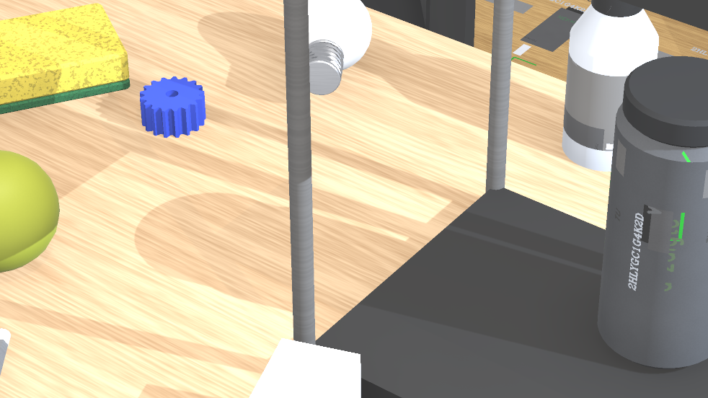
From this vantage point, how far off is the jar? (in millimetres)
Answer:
847 millimeters
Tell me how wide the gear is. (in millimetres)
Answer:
38 millimeters
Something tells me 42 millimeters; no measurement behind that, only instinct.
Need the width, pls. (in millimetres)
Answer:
38 millimeters
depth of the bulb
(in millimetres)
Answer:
1122 millimeters
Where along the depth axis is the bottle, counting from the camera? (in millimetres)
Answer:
1043 millimeters
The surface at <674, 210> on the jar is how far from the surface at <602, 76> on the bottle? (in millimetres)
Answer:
208 millimeters
